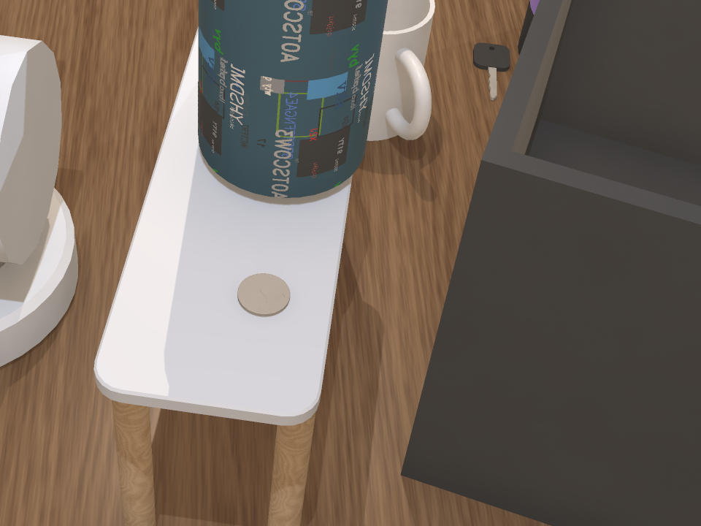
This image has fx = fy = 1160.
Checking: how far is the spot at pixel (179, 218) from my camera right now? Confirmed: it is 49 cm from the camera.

49 cm

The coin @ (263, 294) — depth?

about 46 cm

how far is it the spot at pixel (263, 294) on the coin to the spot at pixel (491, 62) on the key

about 42 cm

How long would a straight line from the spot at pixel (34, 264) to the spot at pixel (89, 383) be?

about 7 cm

